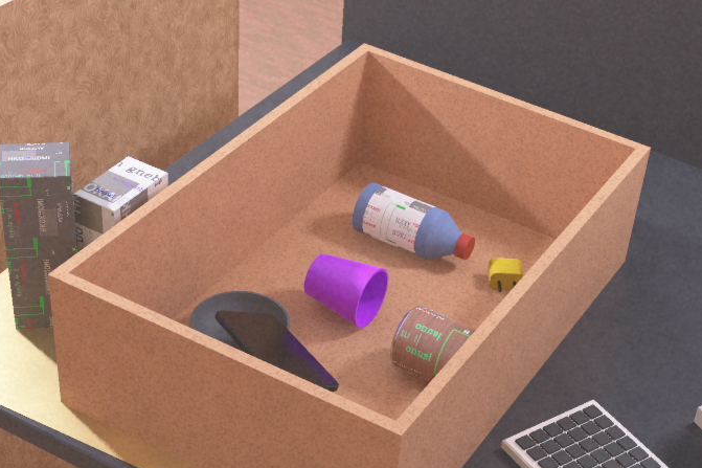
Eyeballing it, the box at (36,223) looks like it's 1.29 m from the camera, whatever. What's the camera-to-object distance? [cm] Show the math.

Real span ≈ 20.9 cm
Edges: (32, 144), (47, 326)
Apparent span = √((47 - 32)² + (326 - 144)²) = 183 px
Focal length ≈ 1410 px
Distance = focal length × real span / apparent span = 1410 × 20.9 / 183 = 161.0 cm
